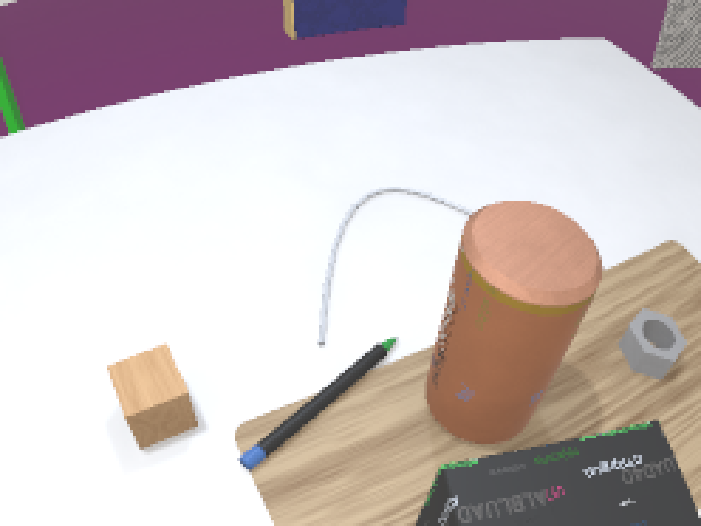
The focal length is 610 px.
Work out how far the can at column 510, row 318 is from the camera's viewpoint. 249 mm
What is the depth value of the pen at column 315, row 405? 325 mm
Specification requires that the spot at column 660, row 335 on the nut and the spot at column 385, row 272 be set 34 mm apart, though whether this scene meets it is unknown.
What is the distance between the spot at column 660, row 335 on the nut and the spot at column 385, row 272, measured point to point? 195 mm
